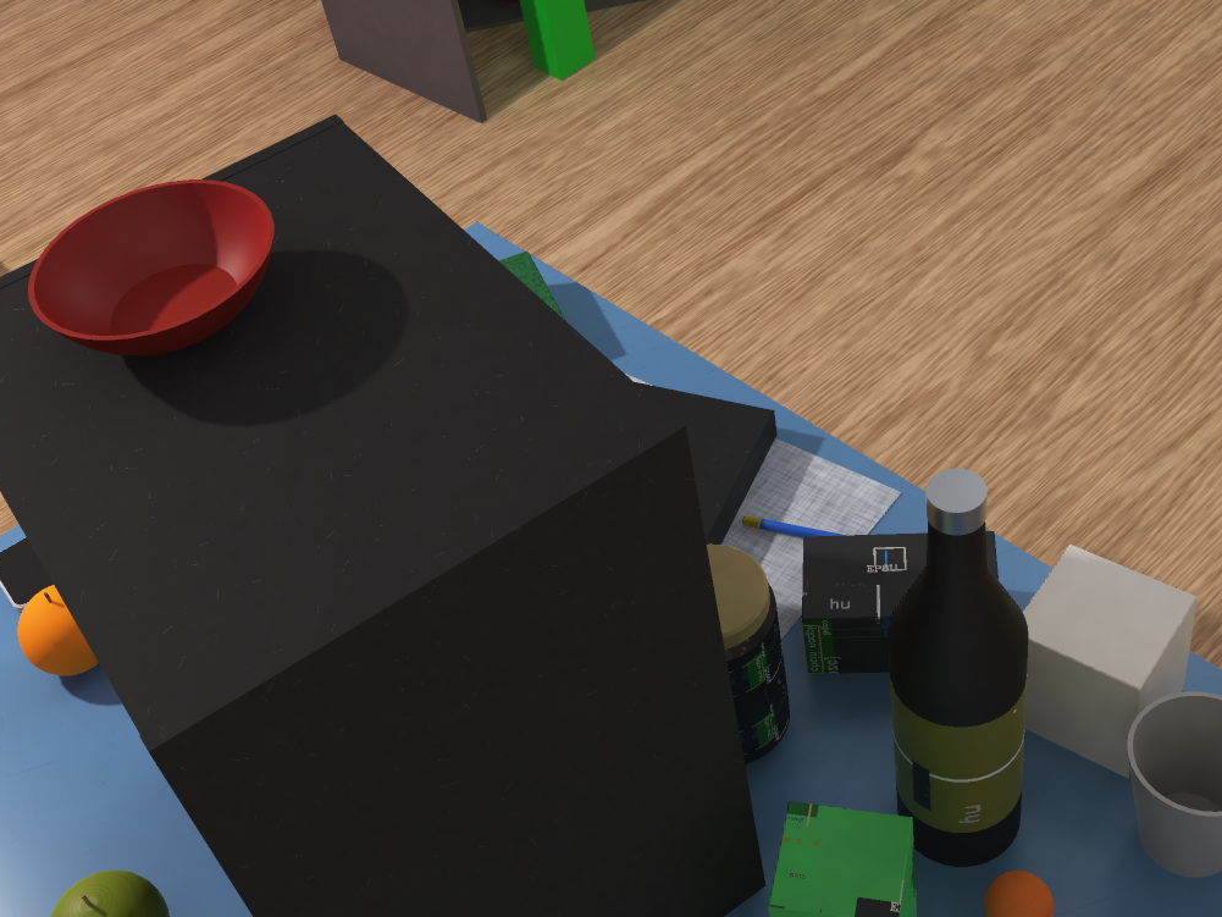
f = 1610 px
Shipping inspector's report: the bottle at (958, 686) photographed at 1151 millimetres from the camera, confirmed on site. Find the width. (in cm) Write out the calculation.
Distance from the camera = 115.1 cm (given)
Edges: (890, 667), (1026, 667)
Apparent size = 1026 - 890 = 136 px
Physical size = distance from the camera * apparent size / focal length = 115.1 * 136 / 1610 = 9.7 cm
